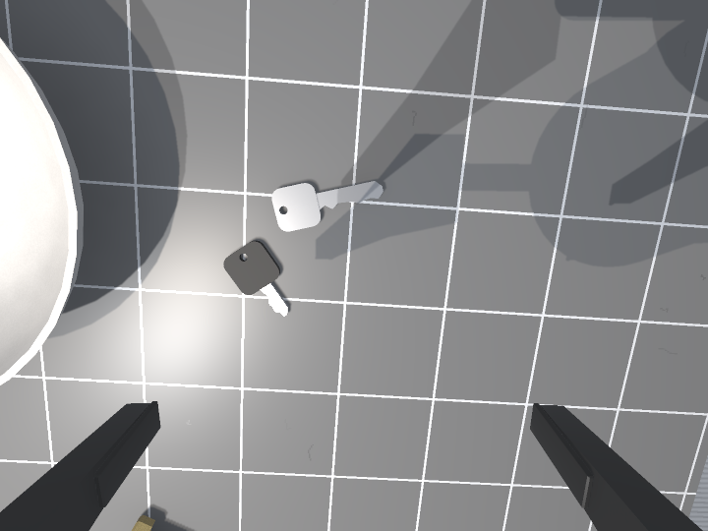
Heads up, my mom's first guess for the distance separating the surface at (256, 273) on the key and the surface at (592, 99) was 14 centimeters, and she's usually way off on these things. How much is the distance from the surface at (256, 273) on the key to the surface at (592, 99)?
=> 18 centimeters.
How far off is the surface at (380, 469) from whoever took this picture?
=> 23.7 centimeters.
